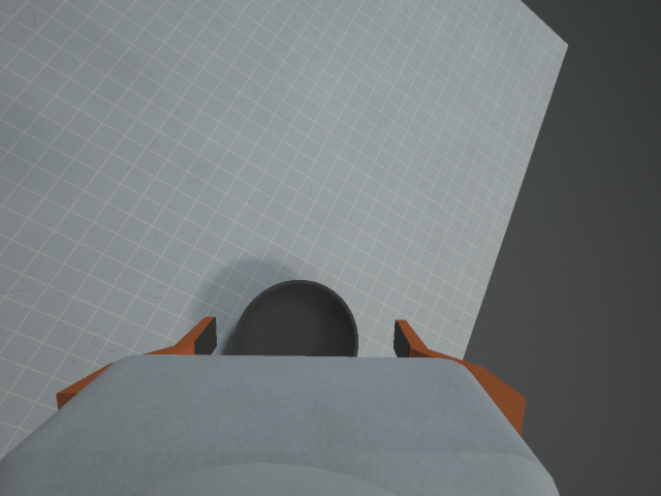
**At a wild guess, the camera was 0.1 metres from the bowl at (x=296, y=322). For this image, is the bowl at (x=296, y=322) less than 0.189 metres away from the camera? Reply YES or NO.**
NO

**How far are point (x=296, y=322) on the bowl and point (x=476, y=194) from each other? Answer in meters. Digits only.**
0.237

